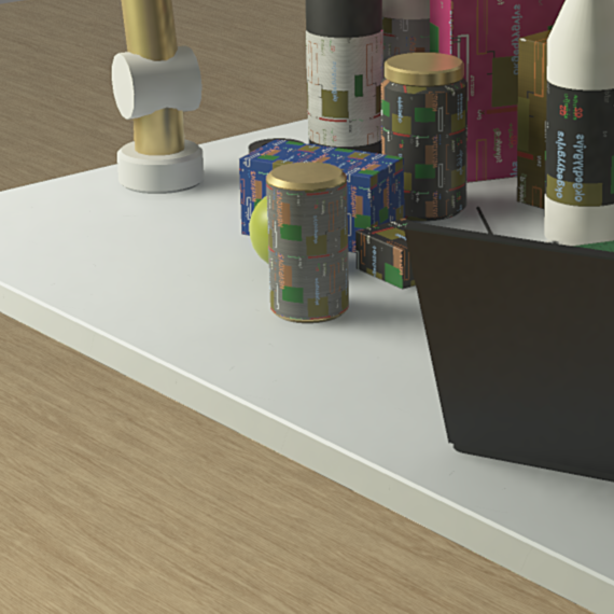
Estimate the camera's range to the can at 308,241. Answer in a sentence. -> I'd estimate 1.67 m.
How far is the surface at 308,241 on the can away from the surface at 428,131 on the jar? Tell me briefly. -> Looks like 0.28 m.
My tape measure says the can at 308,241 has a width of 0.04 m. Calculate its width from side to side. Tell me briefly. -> From what you told me, 0.04 m.
